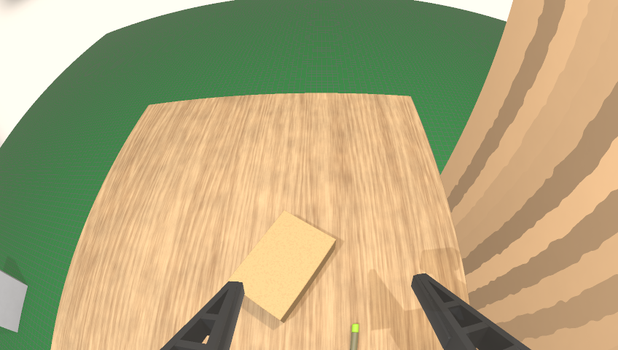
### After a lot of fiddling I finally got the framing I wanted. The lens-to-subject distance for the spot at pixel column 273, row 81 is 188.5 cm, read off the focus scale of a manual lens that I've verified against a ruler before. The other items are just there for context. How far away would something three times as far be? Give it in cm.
565.5 cm

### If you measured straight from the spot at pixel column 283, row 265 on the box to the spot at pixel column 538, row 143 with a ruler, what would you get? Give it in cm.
54.7 cm

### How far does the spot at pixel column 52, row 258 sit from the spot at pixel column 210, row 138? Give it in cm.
155.1 cm

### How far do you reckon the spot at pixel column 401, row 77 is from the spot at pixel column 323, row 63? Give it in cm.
64.3 cm

